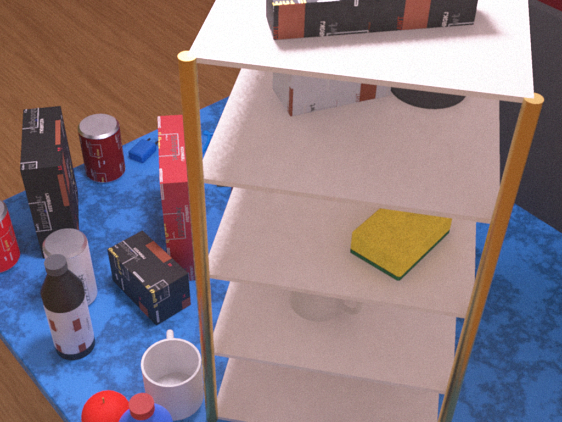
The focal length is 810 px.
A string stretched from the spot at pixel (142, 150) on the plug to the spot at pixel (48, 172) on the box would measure 13 in.
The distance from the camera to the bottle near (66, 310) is 45 in.
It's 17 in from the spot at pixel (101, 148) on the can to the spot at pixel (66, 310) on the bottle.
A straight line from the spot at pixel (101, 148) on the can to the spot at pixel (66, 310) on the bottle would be 17 in long.
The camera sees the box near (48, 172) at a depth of 53 in.
